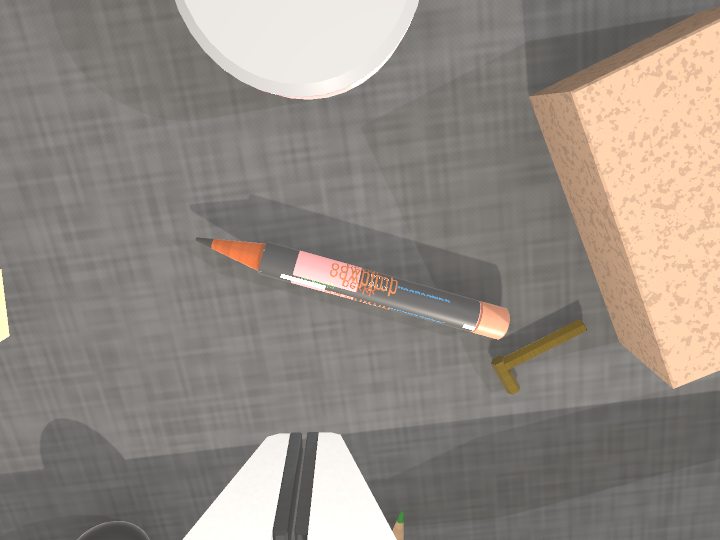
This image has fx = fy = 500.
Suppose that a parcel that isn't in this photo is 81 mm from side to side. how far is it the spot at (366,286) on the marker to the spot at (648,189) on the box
111 mm
